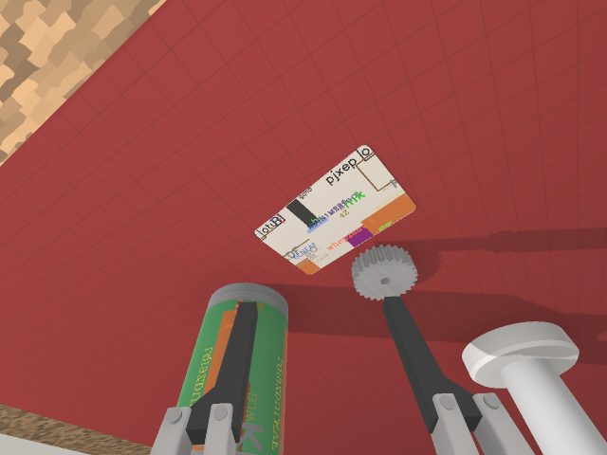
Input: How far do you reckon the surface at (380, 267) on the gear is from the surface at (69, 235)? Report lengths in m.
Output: 0.198
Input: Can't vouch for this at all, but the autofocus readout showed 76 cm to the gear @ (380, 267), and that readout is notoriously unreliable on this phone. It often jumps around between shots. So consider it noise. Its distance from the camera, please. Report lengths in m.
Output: 0.175
